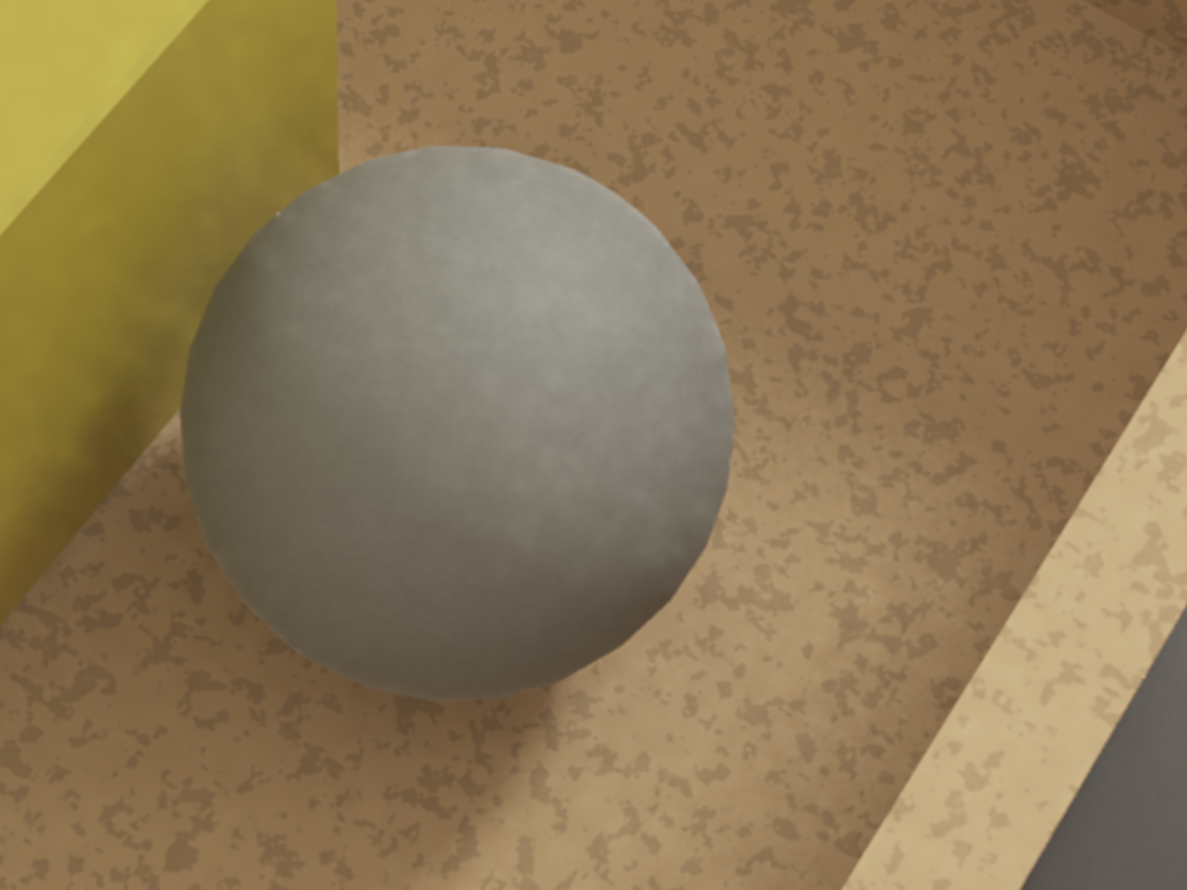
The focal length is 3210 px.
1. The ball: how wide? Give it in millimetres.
About 51 millimetres.
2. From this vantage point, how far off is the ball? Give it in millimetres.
About 281 millimetres.
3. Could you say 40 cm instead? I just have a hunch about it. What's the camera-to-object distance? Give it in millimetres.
About 281 millimetres.
